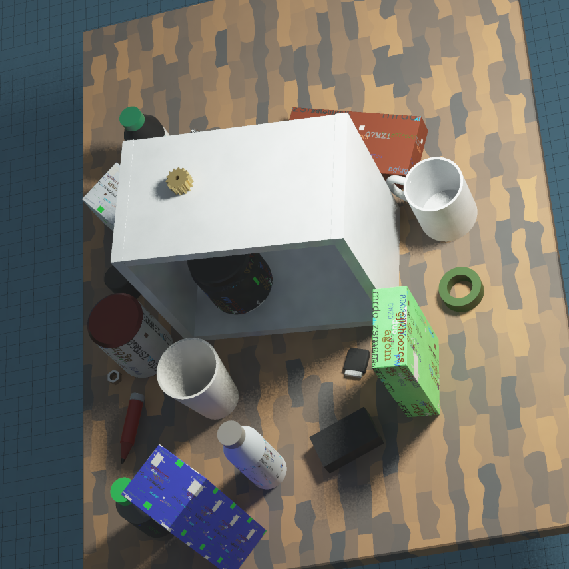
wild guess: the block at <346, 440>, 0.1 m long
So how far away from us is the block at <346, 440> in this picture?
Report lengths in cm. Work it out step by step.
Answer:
True span ~ 7.7 cm
Edge pixels: (318, 455), (375, 424)
Span in the image = sqrt((375 - 318)**2 + (455 - 424)**2) = 65 px
Focal length ~ 1580 px
Distance from the camera = focal length * true span / span in the image = 1580 * 7.7 / 65 = 187.2 cm
